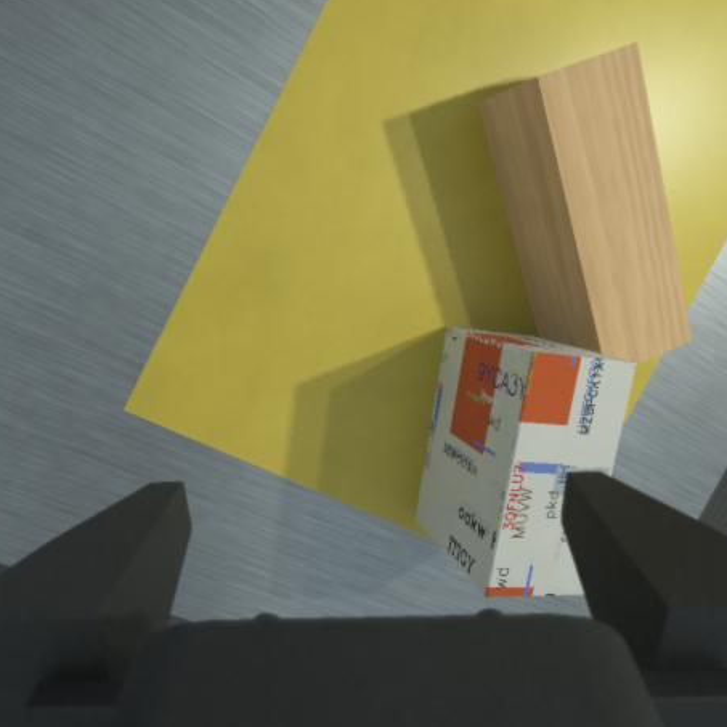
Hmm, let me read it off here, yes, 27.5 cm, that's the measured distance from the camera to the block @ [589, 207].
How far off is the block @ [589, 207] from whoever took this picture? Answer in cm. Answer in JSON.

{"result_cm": 27.5}

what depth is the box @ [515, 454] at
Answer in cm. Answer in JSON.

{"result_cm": 25.2}

